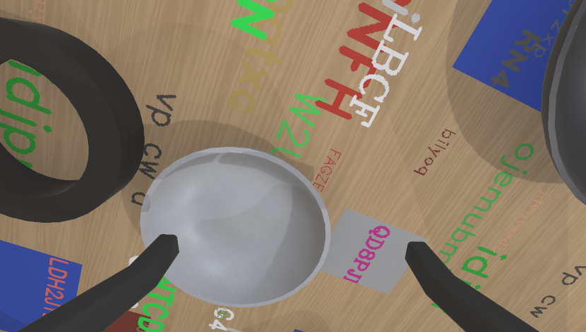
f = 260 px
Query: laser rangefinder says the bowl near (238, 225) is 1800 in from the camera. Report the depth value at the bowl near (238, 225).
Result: I think there's been a mix-up: it looks like 7.2 in, not 1800 in.
